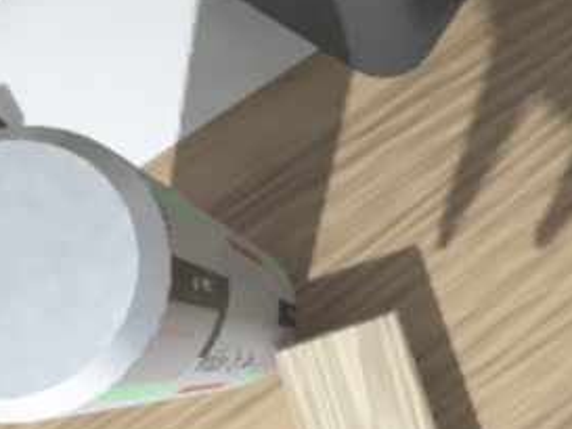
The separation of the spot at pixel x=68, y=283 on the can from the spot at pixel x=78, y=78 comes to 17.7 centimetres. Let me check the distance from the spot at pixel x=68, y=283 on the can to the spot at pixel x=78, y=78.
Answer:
17.7 centimetres
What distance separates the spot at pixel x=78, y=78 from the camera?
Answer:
roughly 29.2 centimetres
